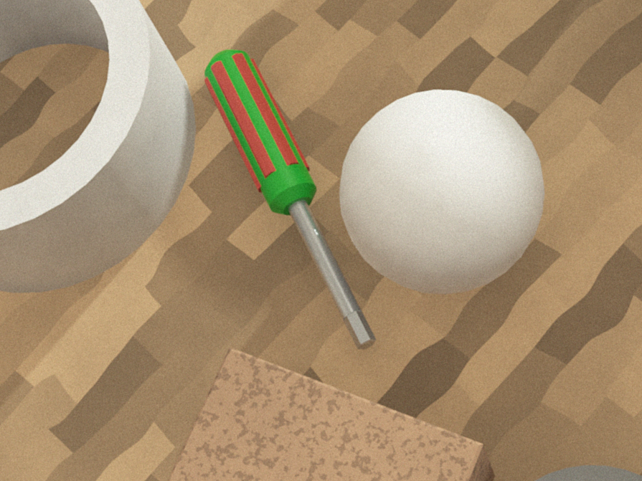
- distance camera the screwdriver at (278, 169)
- Estimated at 0.414 m.
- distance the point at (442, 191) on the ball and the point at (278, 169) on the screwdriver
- Just about 0.071 m.
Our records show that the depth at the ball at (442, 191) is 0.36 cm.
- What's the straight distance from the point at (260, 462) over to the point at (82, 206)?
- The distance is about 0.092 m.
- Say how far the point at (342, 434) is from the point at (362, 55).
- About 0.138 m apart.
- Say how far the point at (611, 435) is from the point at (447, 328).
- I get 0.056 m.
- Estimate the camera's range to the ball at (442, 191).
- I think there's been a mix-up: it looks like 0.359 m, not 0.36 cm.
